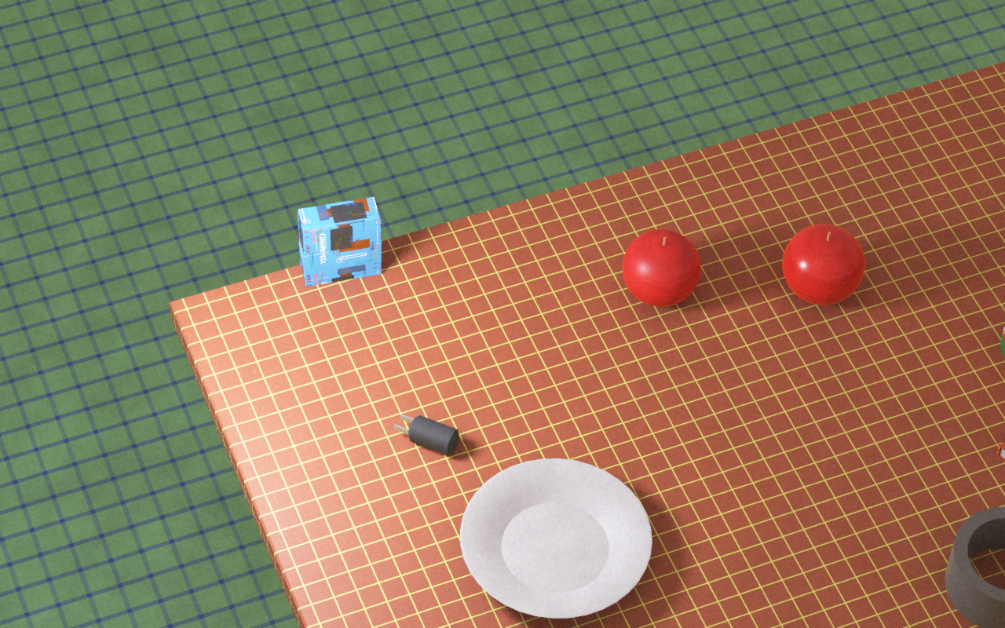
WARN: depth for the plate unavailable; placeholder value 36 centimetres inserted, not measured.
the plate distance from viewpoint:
238 centimetres.
